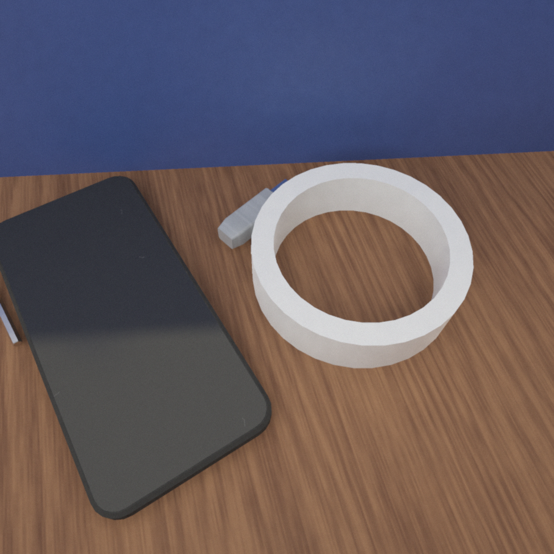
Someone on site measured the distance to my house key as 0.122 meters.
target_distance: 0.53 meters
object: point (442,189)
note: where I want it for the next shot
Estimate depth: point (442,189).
0.255 meters
